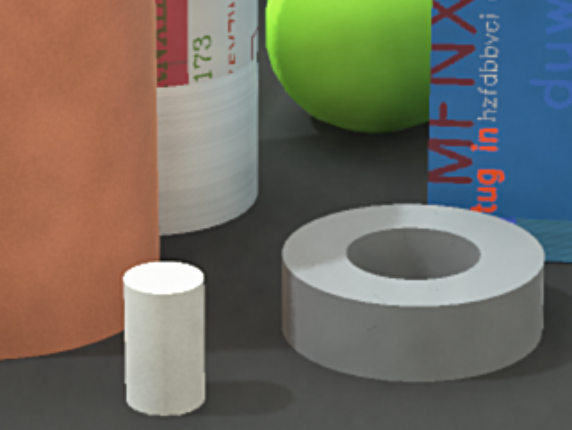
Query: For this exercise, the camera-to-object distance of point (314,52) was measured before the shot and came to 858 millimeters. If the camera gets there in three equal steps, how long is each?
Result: 286 millimeters
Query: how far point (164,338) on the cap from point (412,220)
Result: 91 millimeters
